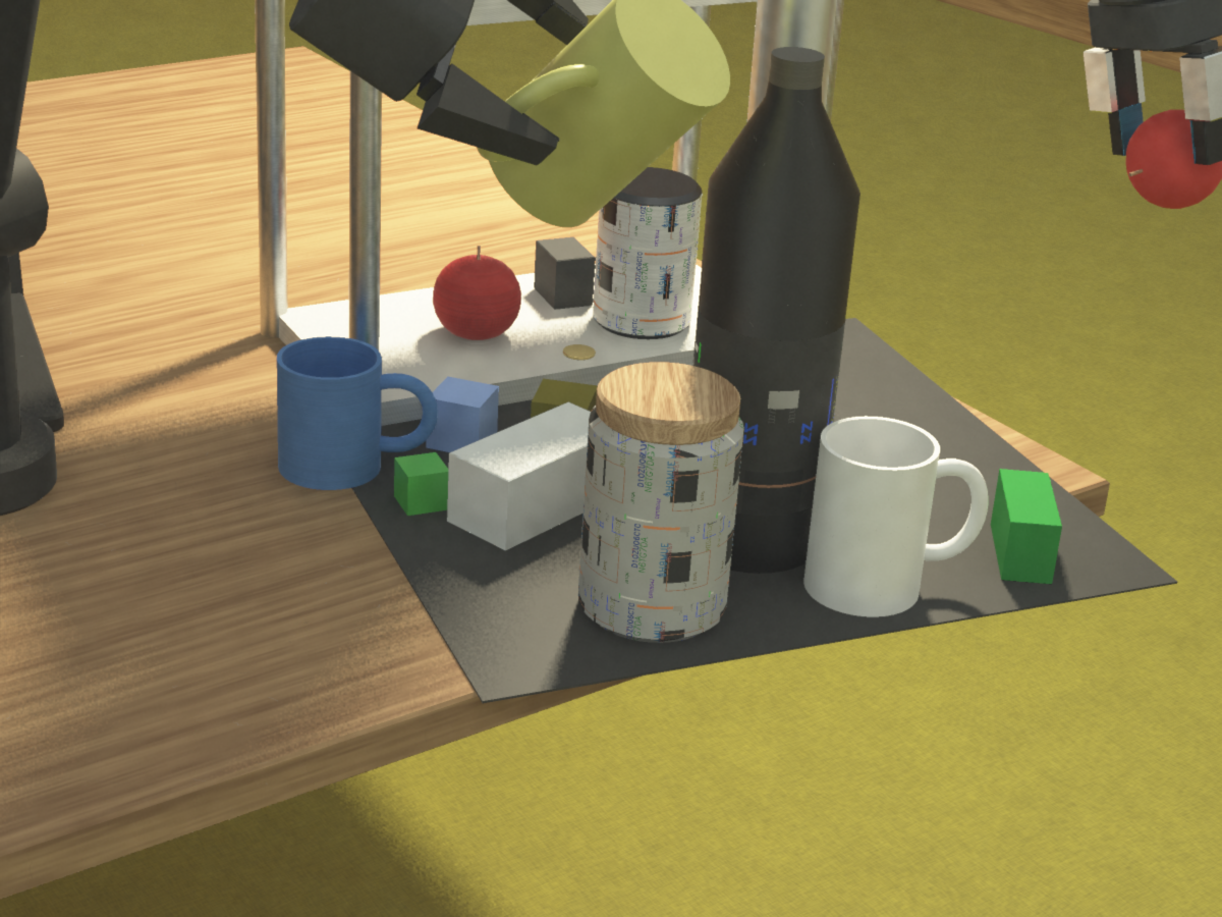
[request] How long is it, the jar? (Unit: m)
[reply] 0.159
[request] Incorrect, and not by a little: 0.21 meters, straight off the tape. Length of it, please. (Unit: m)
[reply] 0.21
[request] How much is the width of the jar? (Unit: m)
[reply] 0.112
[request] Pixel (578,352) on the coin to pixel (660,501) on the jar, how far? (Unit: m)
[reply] 0.493
